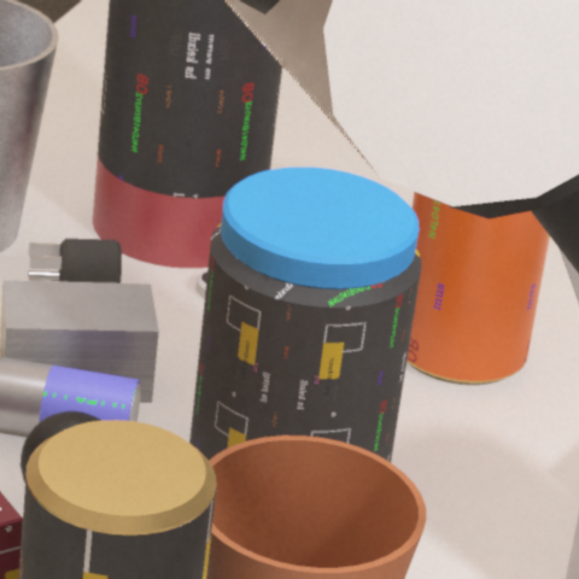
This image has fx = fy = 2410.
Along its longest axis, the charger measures 4.3cm.
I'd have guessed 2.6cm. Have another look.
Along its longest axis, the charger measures 4.3cm.
